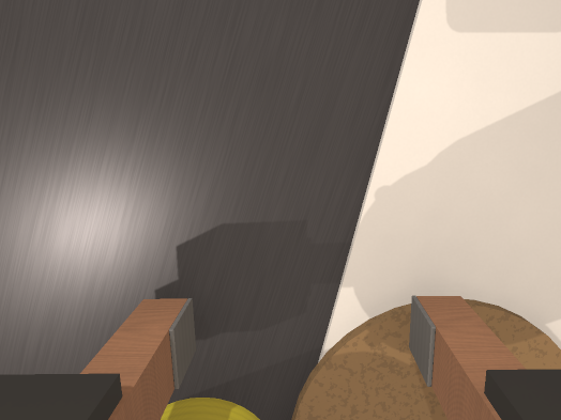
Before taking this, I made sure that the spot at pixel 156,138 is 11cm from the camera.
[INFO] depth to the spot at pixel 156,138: 11cm
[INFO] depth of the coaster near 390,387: 12cm
